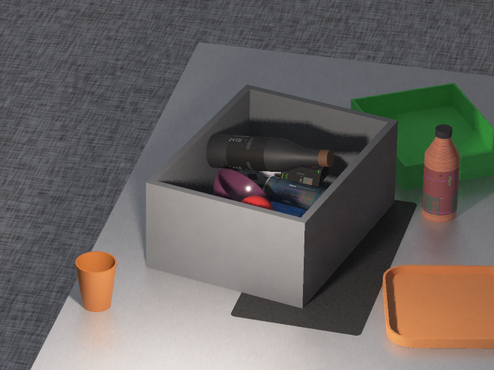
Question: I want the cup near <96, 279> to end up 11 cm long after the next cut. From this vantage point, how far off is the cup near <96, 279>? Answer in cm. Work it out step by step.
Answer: Physical size ≈ 10.3 cm
Endpoints: (96, 251), (96, 311)
Size in the image = 311 - 251 = 60 px
Focal length ≈ 2970 px
Depth = focal length · physical size / size in the image = 2970 · 10.3 / 60 = 509.9 cm
